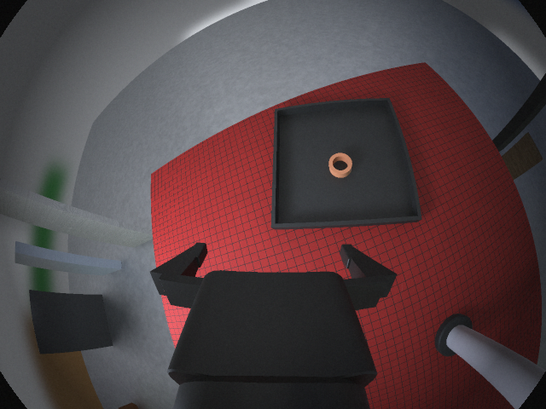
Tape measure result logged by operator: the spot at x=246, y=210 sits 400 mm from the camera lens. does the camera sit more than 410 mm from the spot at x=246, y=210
No.
